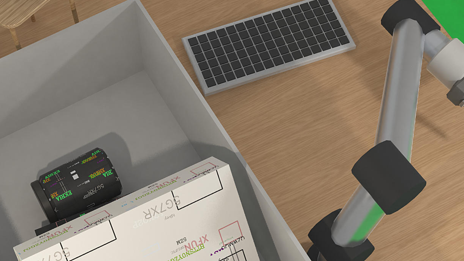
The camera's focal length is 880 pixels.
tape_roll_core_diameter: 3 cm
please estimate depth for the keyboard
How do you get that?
True size ≈ 30.1 cm
Endpoints: (192, 67), (342, 19)
Apparent size = sqrt((342 - 192)^2 + (67 - 19)^2) = 157 px
Depth = focal length * true size / apparent size = 880 * 30.1 / 157 = 168.7 cm
